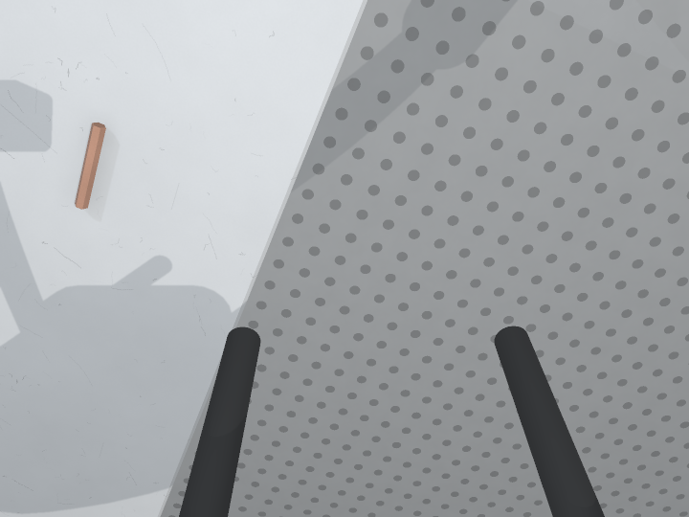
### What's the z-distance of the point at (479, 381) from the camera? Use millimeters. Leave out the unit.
1420

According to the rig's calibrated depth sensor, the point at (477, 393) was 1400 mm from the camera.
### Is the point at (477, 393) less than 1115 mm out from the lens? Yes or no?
No

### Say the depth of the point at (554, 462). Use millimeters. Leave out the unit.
137

